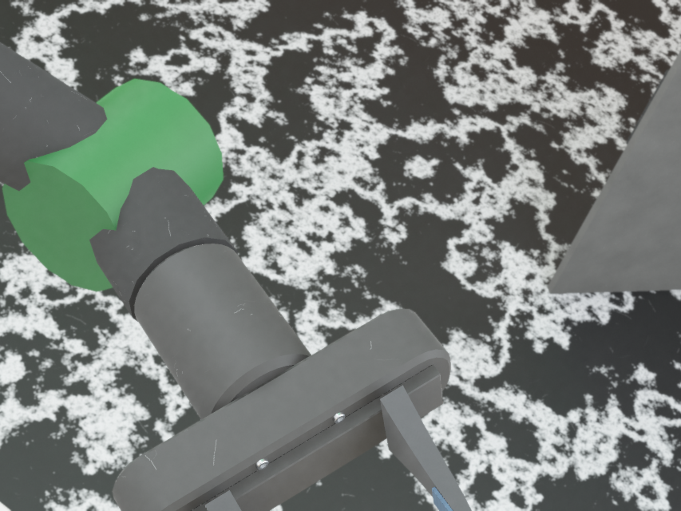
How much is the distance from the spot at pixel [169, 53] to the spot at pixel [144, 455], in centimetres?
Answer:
171.9 centimetres
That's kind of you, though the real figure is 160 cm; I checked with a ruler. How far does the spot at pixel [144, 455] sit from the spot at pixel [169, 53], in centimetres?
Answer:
160 centimetres
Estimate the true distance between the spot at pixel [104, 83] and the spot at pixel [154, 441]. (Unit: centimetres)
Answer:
62.5 centimetres
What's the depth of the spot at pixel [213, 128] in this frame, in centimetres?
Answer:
190.2 centimetres
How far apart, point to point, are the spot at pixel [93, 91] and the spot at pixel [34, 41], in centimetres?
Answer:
13.2 centimetres
